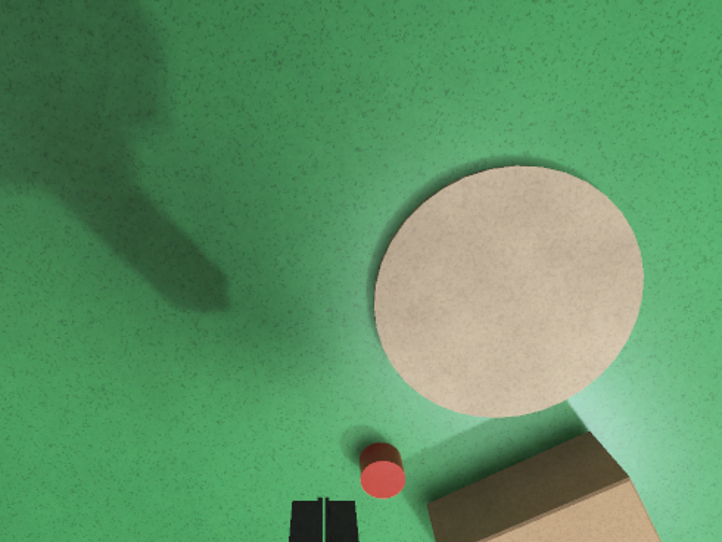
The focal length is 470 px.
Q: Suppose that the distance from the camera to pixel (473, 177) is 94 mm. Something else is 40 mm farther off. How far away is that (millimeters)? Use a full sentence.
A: That comes to 134 mm.
